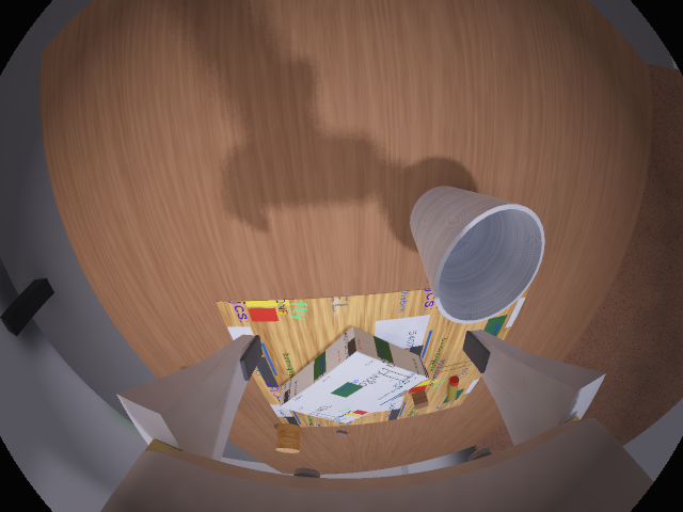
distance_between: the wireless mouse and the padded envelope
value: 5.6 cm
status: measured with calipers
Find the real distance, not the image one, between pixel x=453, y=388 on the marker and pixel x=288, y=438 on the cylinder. 34.4 cm
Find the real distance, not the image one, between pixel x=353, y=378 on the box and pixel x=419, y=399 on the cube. 19.2 cm
